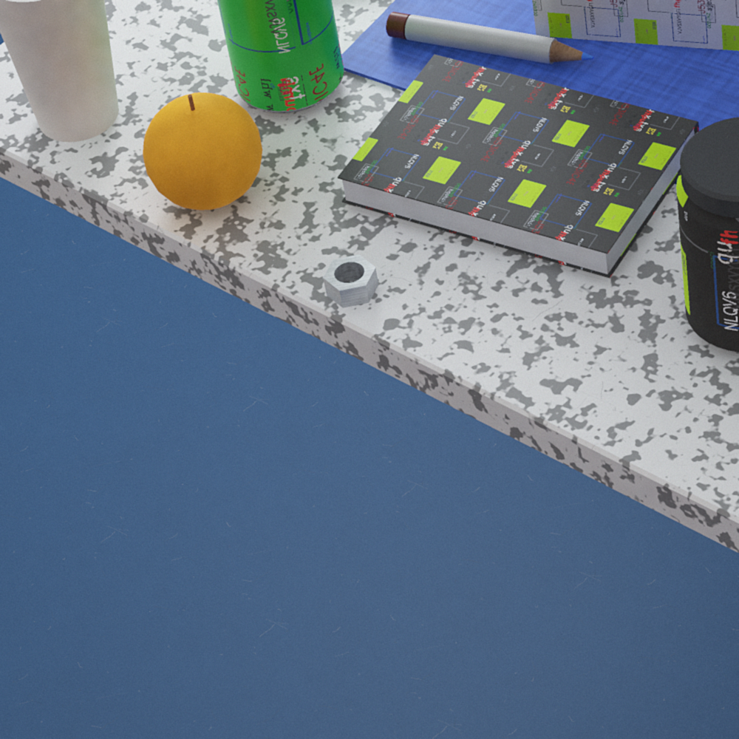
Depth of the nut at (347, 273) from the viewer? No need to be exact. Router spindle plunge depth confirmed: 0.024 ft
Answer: Approx. 5 ft.
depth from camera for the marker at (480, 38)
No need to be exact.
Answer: Approx. 6 ft.
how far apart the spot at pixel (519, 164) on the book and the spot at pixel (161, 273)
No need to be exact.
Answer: Approx. 3 ft.
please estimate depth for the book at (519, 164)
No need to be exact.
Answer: Approx. 5 ft.
